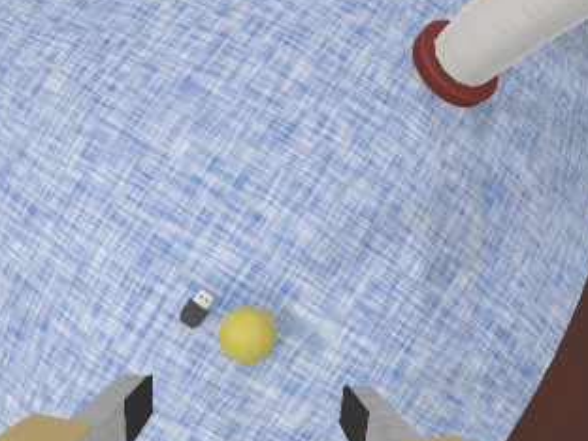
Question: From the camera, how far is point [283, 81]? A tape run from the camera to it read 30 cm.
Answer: 30 cm

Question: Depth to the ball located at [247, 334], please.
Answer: 23.5 cm

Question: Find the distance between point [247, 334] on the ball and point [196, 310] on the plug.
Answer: 5.2 cm

